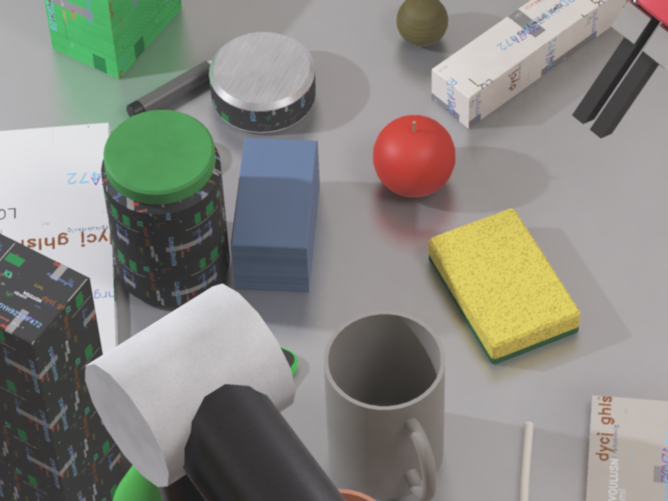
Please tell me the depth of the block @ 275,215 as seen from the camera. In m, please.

1.835 metres

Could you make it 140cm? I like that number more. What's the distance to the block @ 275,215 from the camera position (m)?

1.835 metres

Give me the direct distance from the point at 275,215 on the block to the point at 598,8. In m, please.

0.346 metres

